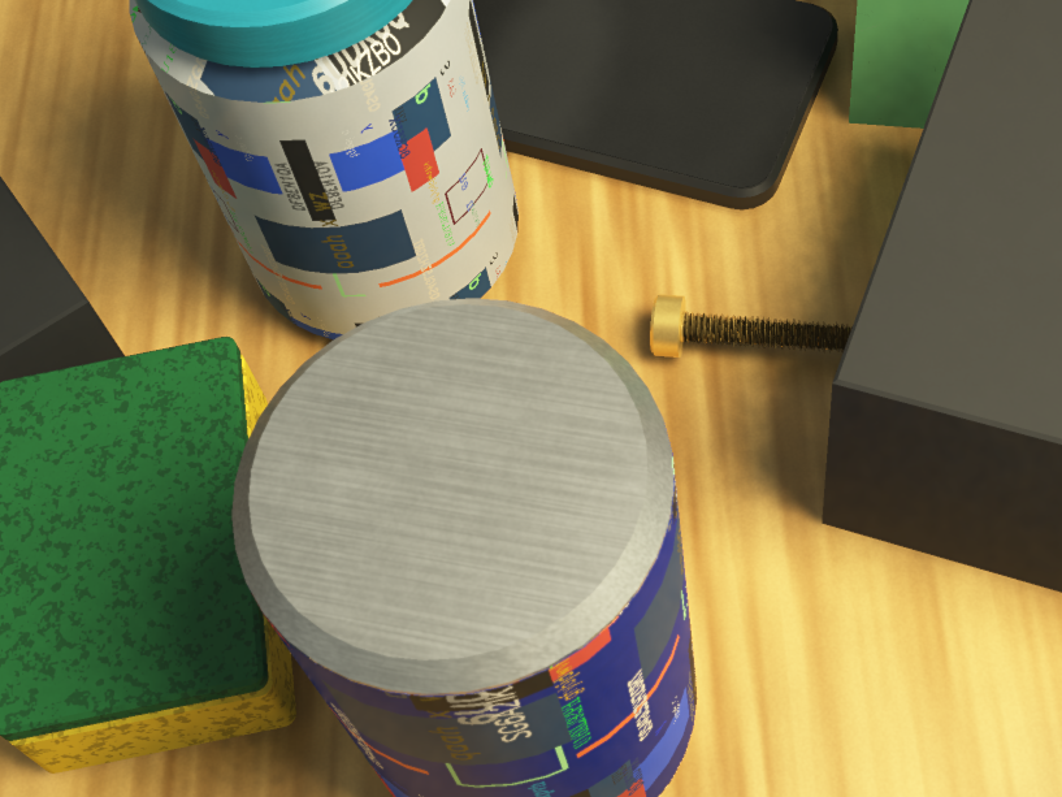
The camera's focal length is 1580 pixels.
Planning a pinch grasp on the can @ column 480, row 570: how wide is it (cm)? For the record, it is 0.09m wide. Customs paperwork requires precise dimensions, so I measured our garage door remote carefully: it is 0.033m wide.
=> 9 centimeters.
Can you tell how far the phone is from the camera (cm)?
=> 53 centimeters.
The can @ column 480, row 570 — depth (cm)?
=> 31.2 centimeters.
